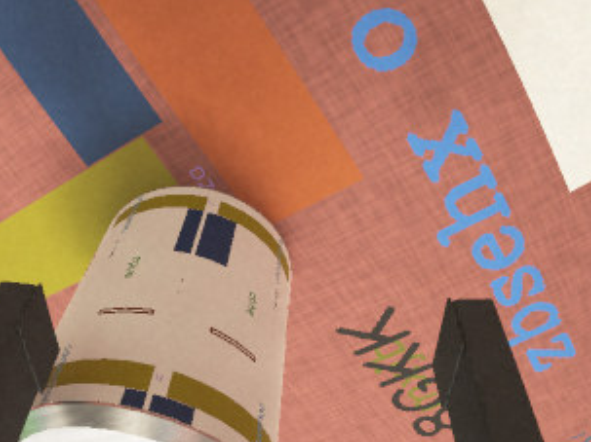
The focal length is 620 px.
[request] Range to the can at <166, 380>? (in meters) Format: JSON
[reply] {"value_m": 0.146}
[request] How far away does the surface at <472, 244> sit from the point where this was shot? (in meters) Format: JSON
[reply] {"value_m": 0.234}
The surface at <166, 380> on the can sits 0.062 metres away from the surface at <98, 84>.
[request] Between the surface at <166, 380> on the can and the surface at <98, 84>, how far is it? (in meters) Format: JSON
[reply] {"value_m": 0.062}
